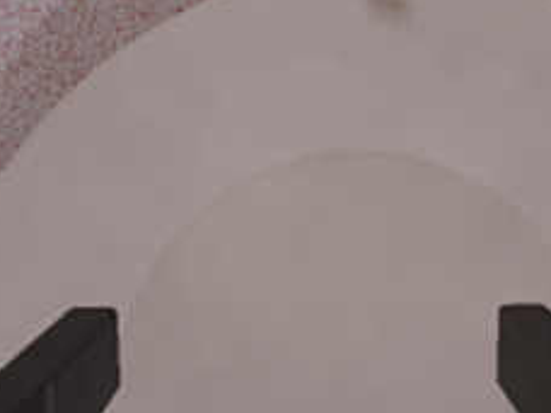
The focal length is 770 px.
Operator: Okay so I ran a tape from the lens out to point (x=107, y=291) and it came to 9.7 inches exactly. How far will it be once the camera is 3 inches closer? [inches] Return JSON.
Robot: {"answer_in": 6.7}
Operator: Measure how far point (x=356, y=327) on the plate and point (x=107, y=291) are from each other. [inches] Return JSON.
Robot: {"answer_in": 3.2}
